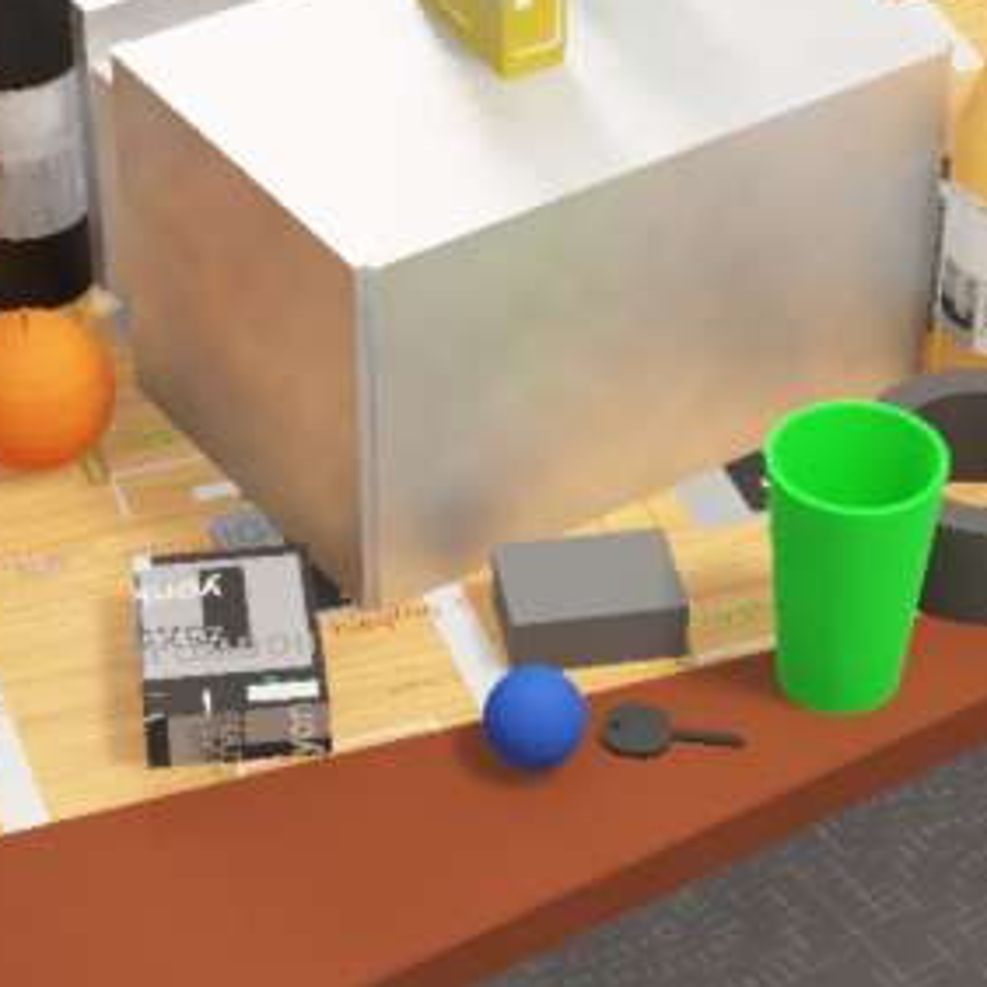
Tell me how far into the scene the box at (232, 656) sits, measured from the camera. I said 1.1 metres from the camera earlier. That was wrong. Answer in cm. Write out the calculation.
True span ≈ 6.9 cm
Edges: (140, 663), (321, 648)
Span in the image = √((321 − 140)² + (663 − 648)²) = 182 px
Focal length ≈ 3520 px
Depth = focal length × true span ÷ span in the image = 3520 × 6.9 ÷ 182 = 133.5 cm
